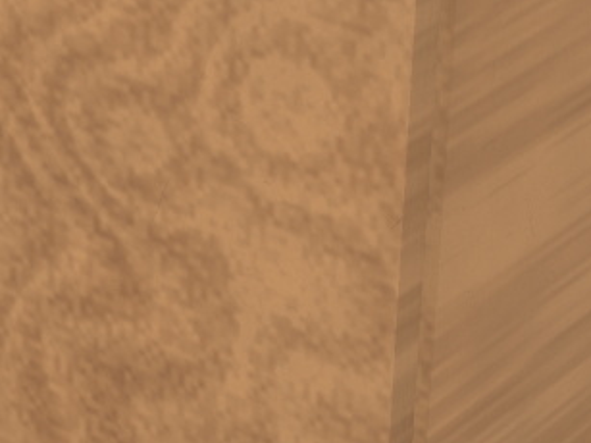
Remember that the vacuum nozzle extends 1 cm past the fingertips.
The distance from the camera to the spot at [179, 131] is 62.8 cm.
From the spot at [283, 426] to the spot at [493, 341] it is 4.6 cm.
